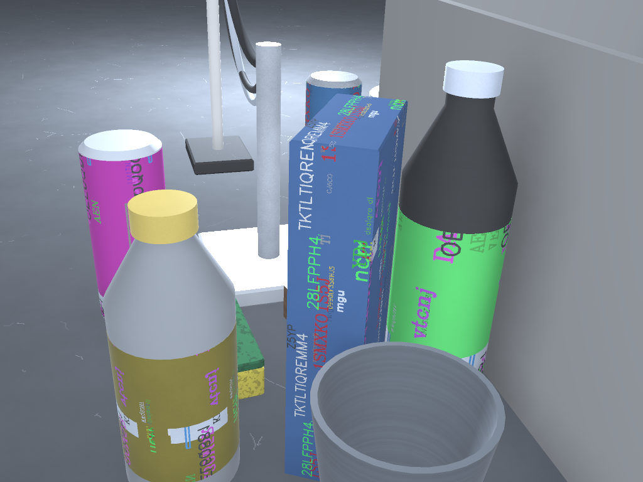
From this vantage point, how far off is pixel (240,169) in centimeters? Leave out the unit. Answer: 74.5
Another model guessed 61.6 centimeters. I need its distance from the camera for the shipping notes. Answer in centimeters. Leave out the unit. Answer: 74.5
